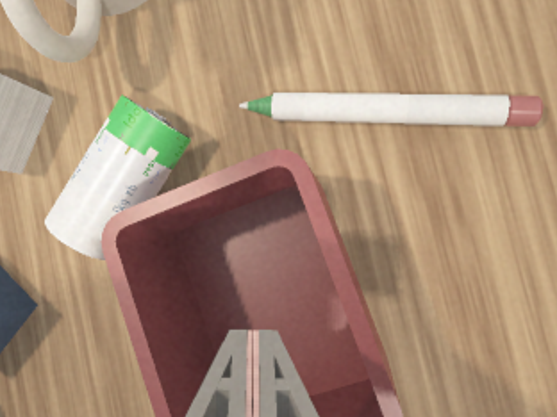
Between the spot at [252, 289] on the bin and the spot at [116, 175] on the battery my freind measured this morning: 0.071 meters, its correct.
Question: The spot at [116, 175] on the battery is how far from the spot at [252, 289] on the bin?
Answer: 0.071 meters

